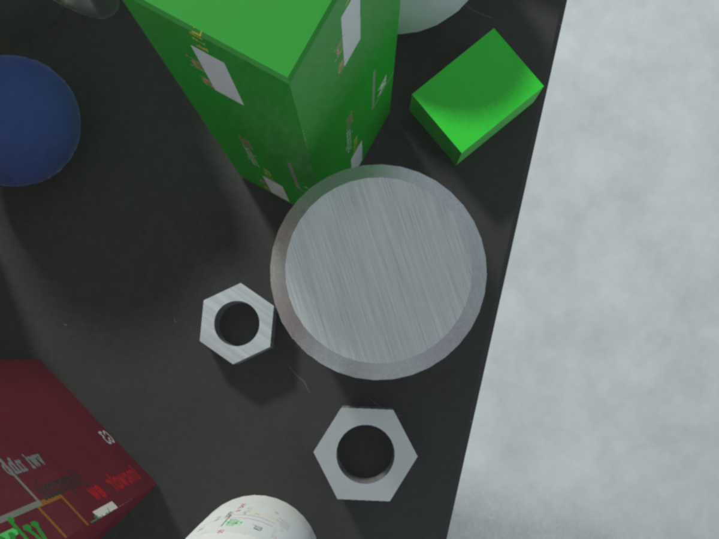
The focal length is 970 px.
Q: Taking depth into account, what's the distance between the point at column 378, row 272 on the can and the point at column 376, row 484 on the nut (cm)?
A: About 13.4 centimetres.
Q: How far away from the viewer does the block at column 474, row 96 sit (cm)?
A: About 35.2 centimetres.
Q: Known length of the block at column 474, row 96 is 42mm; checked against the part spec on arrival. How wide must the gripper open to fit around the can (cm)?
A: About 5.2 centimetres.
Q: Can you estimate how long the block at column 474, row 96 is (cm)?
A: 4.2 centimetres.
